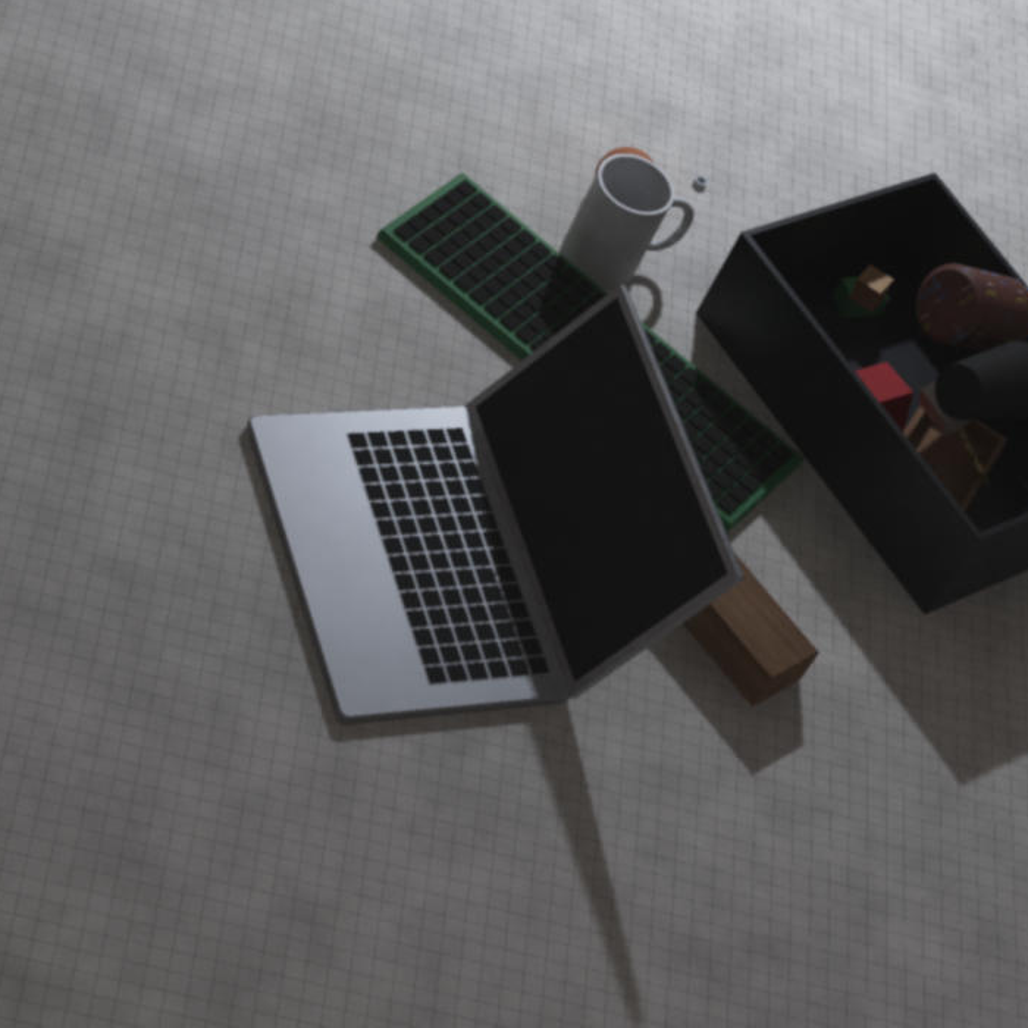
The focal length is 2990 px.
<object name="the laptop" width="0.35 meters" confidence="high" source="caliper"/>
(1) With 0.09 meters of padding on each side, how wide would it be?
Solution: 0.53 meters
